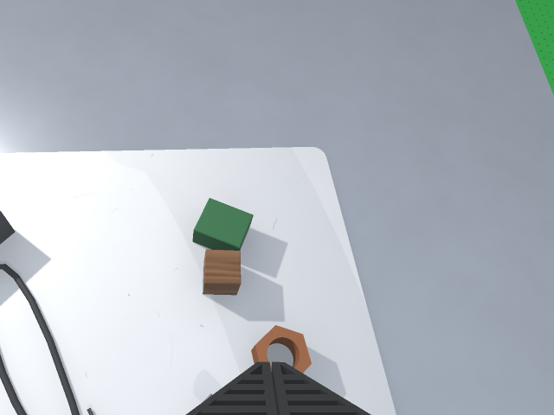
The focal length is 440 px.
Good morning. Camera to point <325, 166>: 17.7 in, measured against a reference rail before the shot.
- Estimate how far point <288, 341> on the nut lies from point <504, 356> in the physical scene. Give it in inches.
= 7.7
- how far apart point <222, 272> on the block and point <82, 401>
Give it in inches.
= 5.2
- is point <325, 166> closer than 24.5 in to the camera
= Yes
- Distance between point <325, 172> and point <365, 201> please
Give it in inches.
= 1.9
